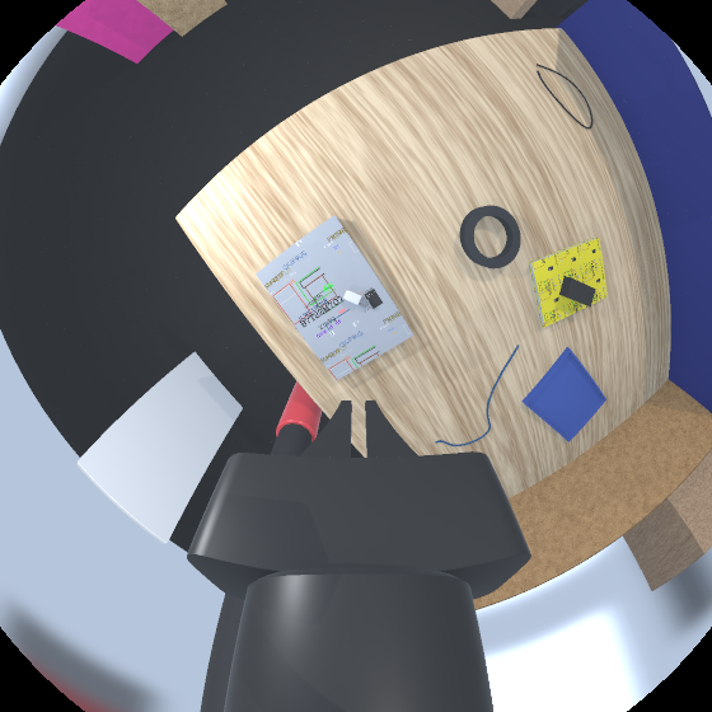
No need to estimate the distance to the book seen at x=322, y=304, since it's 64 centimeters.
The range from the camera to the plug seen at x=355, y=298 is 61.6 centimeters.
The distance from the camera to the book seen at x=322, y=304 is 64 centimeters.
